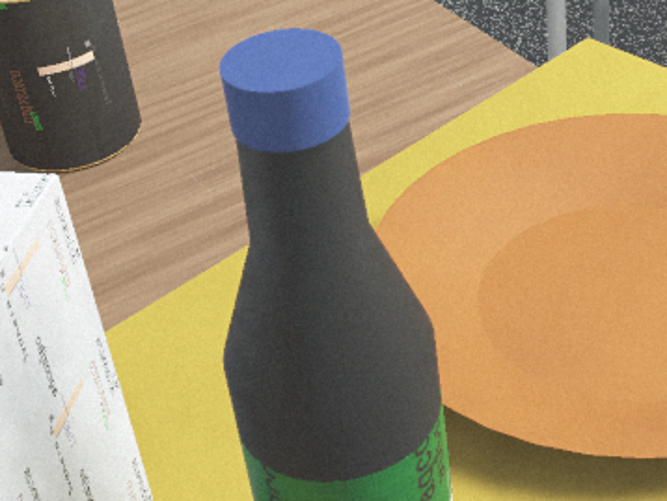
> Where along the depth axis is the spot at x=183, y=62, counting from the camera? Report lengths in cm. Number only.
80.7
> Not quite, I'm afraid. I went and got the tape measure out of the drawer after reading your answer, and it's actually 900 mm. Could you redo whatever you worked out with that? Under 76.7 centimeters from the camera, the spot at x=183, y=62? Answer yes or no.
no
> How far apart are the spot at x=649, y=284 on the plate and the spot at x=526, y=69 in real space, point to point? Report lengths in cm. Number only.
22.5
